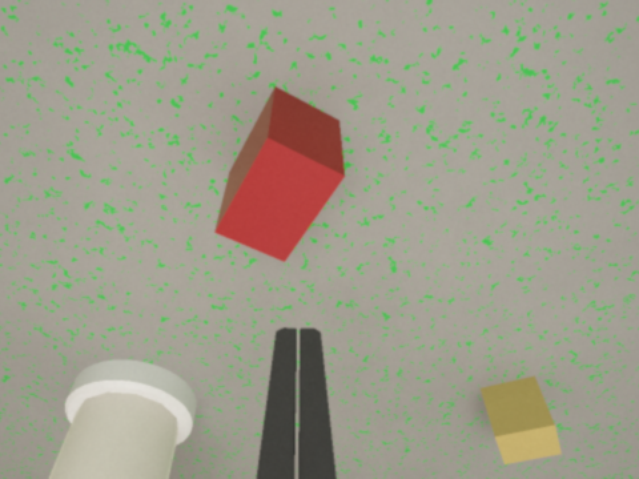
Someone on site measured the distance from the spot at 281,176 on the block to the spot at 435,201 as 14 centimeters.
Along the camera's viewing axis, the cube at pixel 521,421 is 46.5 centimeters out.
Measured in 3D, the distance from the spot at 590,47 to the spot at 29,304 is 45.4 centimeters.
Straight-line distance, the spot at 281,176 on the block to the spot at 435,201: 14 centimeters.
